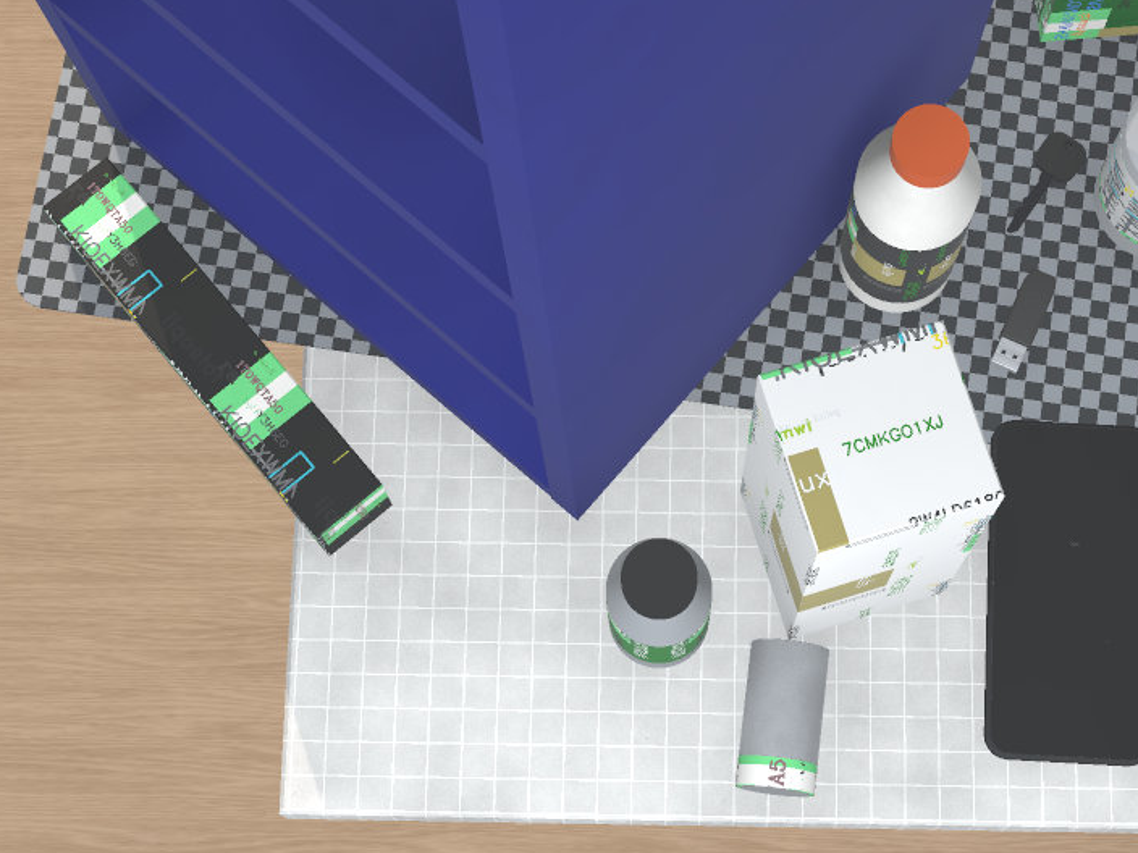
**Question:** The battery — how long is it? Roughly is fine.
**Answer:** 6 cm.

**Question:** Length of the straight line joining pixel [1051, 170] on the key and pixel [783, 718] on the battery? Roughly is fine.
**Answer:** 28 cm.

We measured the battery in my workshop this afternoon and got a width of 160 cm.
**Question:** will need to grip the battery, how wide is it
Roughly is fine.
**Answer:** It looks closer to 3 cm, so I'd double-check that 160 cm.

